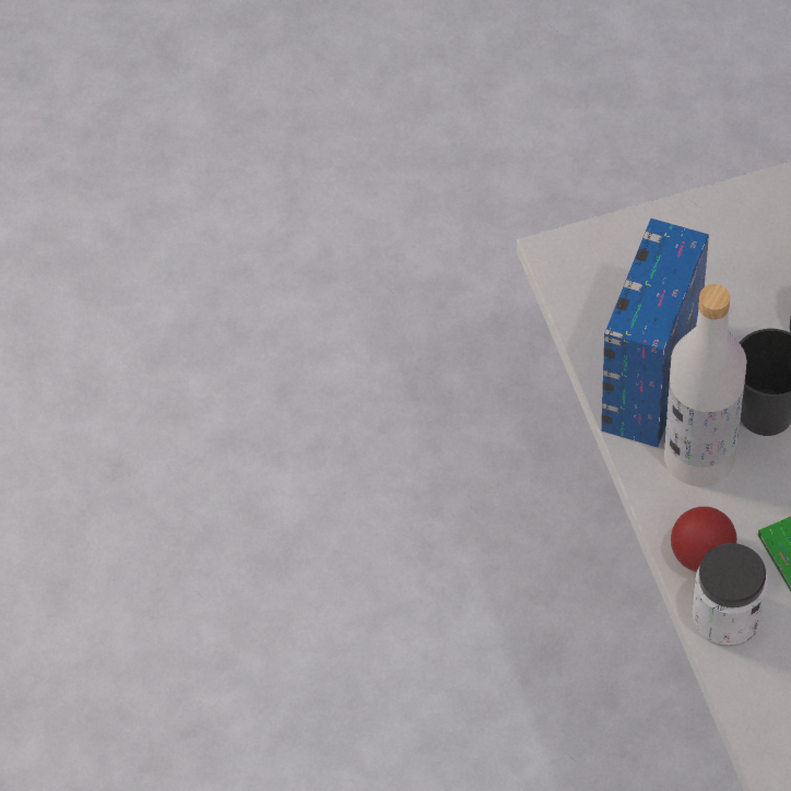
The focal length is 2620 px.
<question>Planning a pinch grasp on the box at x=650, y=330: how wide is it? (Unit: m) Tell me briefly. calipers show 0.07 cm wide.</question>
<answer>It looks closer to 0.07 m, so I'd double-check that 0.07 cm.</answer>
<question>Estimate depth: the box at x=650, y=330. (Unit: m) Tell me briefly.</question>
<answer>About 2.65 m.</answer>
